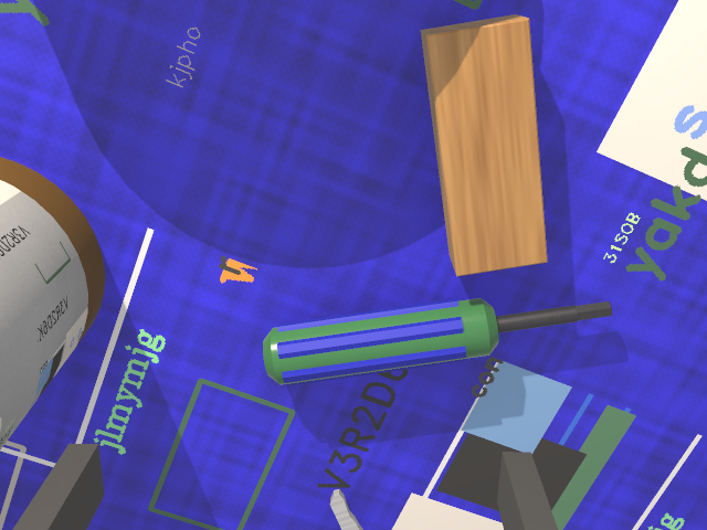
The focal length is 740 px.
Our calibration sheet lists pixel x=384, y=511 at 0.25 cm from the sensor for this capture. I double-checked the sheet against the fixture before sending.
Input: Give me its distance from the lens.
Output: Roughly 0.25 meters. The 0.25 cm figure must have the wrong number or unit.
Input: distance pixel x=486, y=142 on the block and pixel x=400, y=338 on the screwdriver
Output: 0.059 meters
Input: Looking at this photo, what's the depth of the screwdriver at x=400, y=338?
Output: 0.207 meters
